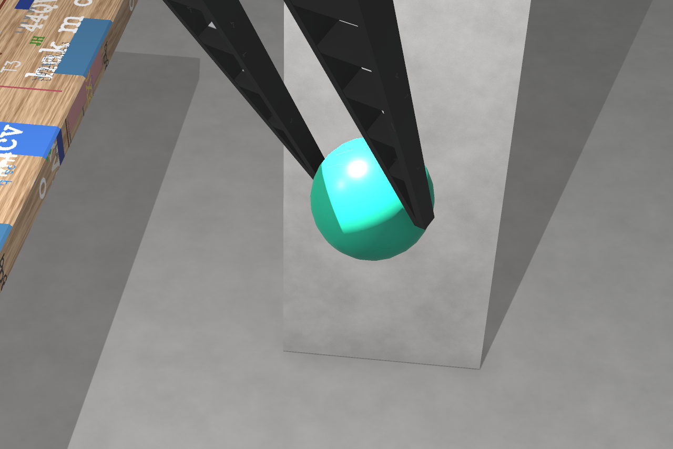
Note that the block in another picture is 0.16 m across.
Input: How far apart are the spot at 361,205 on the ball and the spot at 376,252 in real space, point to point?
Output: 0.018 m
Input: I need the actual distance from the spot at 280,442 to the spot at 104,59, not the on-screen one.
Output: 0.619 m
